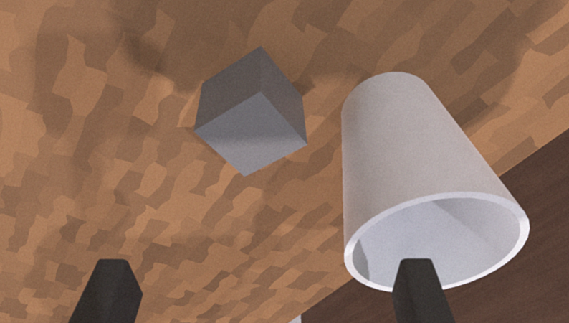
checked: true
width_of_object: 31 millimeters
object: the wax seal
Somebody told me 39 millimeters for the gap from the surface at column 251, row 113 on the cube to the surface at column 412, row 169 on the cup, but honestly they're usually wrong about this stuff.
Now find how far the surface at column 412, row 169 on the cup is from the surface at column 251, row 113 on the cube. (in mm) 68 millimeters
